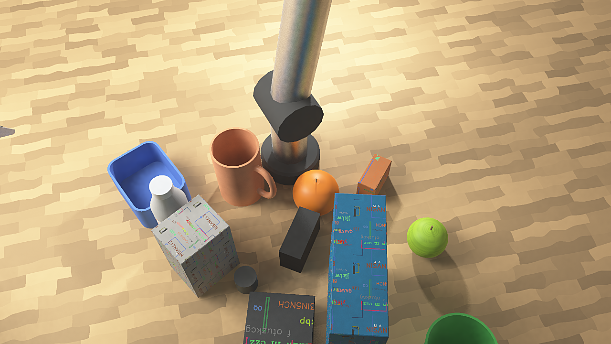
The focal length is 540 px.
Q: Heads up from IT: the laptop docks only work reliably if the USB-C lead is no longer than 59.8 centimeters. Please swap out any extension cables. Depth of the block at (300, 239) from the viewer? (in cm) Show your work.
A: Real size ≈ 4.2 cm
Endpoints: (286, 233), (312, 244)
Size in the image = √((312 − 286)² + (244 − 233)²) = 28 px
Depth = focal length × real size ÷ size in the image = 540 × 4.2 ÷ 28 = 81.0 cm
